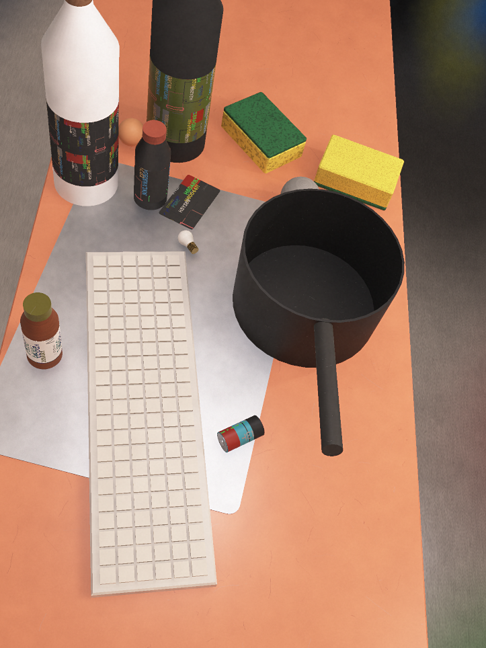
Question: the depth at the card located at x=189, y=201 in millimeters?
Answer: Close to 1099 millimetres.

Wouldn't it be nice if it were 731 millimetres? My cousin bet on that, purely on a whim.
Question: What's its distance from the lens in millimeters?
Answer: It's about 1099 millimetres away.

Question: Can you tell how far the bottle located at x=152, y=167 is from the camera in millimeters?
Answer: It's roughly 1009 millimetres from the lens.

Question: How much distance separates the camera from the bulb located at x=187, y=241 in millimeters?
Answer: Roughly 1042 millimetres.

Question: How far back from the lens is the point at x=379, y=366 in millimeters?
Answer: Estimated at 1003 millimetres.

